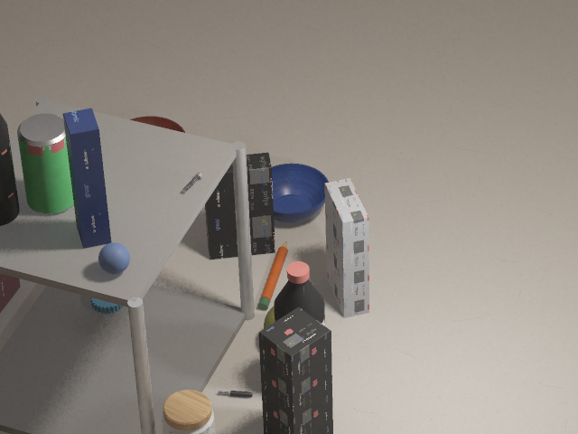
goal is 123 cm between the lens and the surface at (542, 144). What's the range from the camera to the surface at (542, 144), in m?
3.37 metres

